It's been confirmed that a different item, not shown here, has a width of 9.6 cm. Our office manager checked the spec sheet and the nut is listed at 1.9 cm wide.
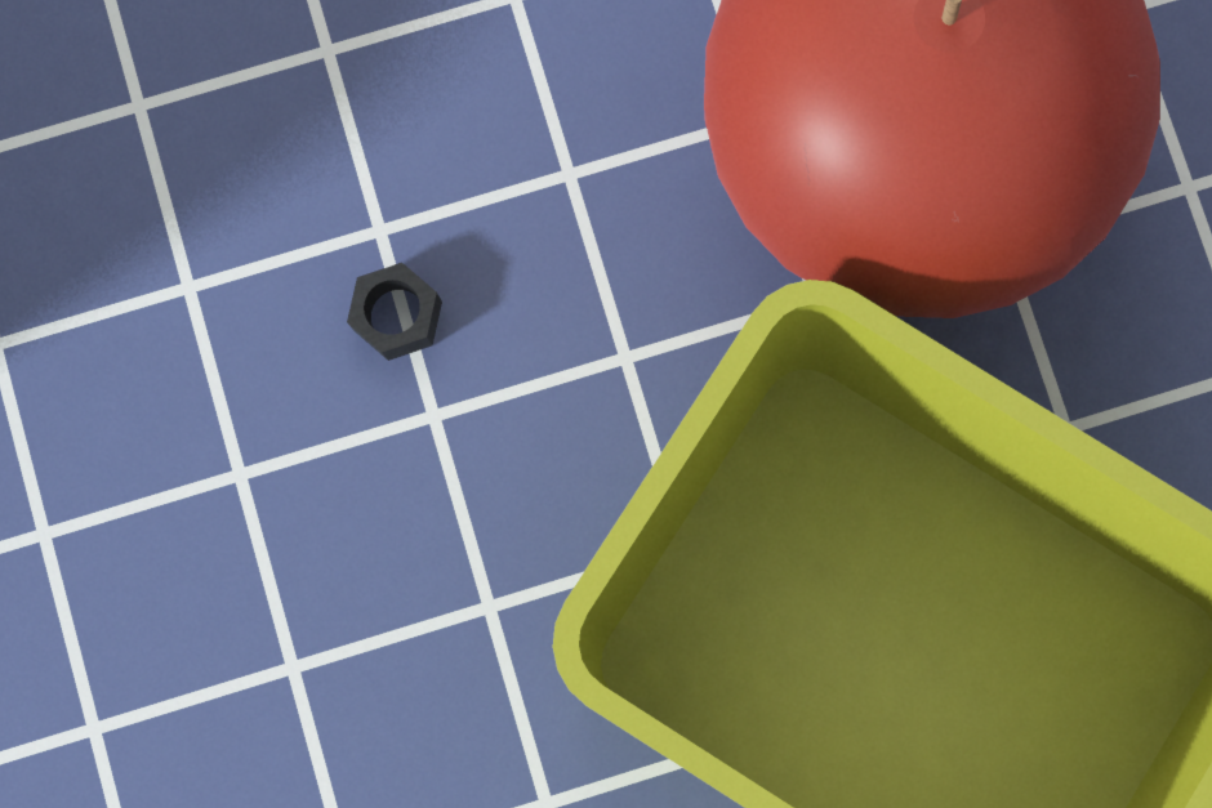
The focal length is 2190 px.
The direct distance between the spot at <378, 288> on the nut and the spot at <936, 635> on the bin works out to 12.6 cm.
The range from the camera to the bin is 41.3 cm.
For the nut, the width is 1.9 cm.
